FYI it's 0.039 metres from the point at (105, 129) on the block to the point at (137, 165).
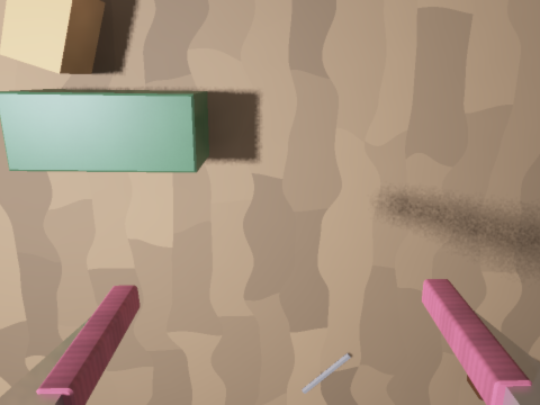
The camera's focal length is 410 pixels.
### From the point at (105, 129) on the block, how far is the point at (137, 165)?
0.039 metres

